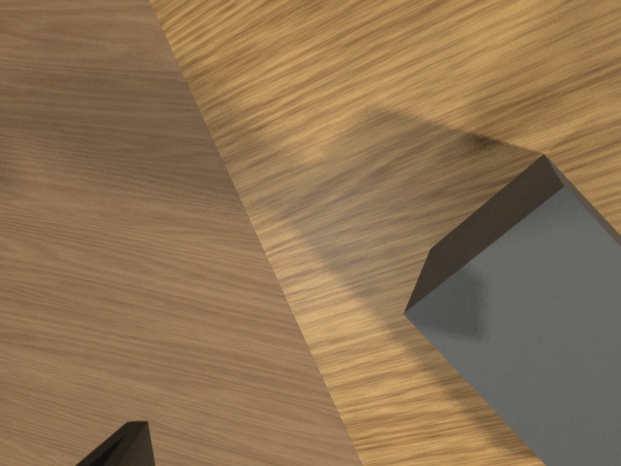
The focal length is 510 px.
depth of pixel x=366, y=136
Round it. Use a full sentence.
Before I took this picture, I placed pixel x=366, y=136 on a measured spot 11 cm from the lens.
Relative to the camera, pixel x=366, y=136 sits at a depth of 11 cm.

